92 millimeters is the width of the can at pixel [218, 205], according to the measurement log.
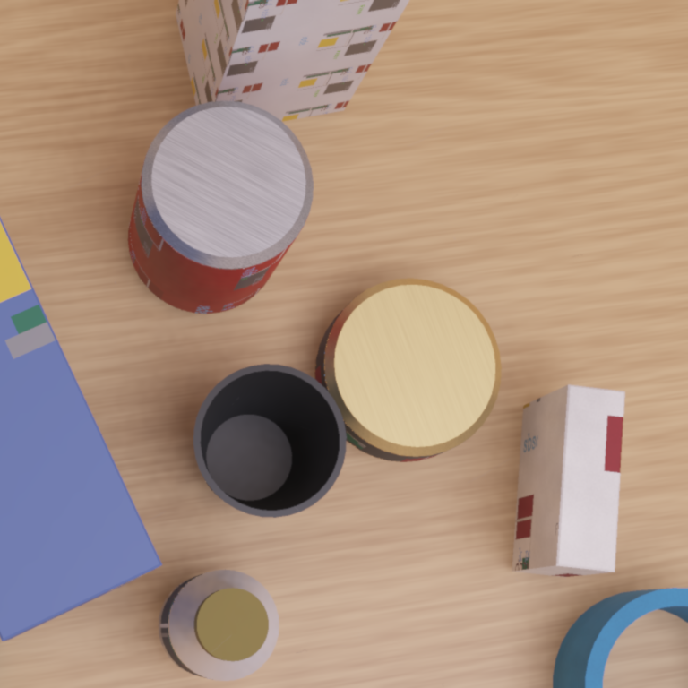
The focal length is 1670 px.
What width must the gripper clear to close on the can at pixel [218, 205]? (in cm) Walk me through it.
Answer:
True span ≈ 9.2 cm (from the question)
Answer: 9.2 cm
